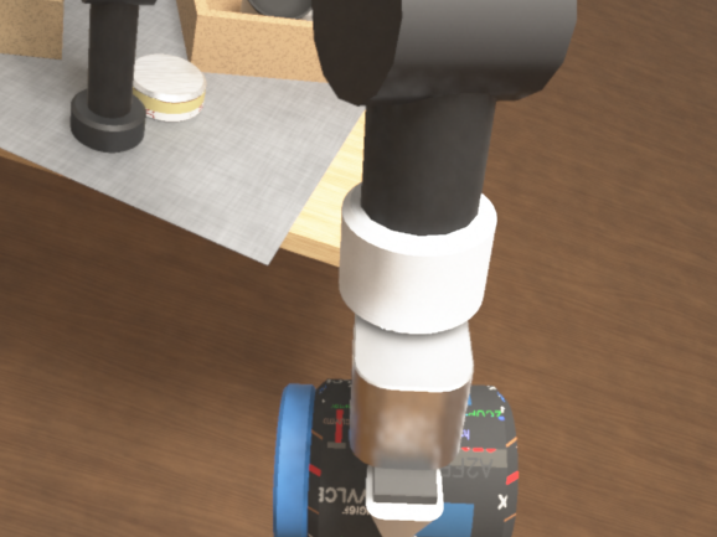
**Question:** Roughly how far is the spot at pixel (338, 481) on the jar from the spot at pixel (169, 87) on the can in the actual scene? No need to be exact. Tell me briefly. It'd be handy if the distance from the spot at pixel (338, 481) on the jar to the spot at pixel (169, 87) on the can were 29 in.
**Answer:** Roughly 25 in.

